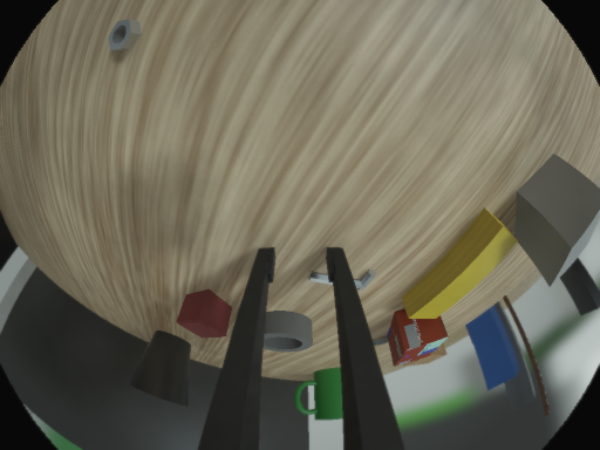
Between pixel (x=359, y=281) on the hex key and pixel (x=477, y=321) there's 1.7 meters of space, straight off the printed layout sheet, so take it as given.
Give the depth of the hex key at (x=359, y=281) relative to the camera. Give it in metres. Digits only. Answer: 0.095
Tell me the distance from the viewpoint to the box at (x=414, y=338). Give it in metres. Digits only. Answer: 0.104
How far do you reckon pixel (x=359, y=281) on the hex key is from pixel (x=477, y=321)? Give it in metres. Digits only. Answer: 1.7
